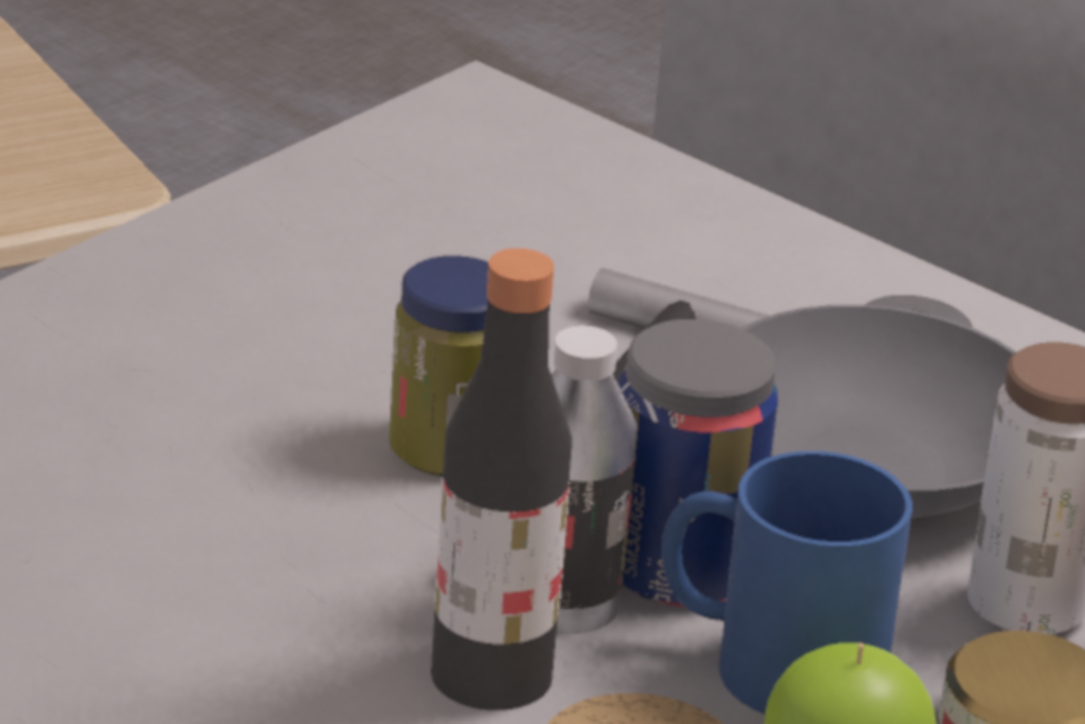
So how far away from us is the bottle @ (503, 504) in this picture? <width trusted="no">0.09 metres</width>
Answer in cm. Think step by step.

Physical span ≈ 5.9 cm
Edge pixels: (444, 475), (569, 483)
Span in the image = sqrt((569 - 444)^2 + (483 - 475)^2) = 125 px
Focal length ≈ 3820 px
Distance = focal length * physical span / span in the image = 3820 * 5.9 / 125 = 180.3 cm
